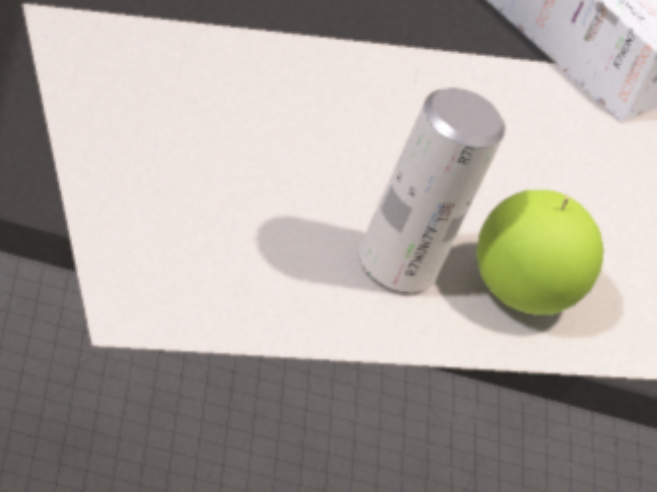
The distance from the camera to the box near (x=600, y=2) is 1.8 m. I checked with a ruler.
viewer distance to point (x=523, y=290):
1.6 m
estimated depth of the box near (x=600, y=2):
1.8 m
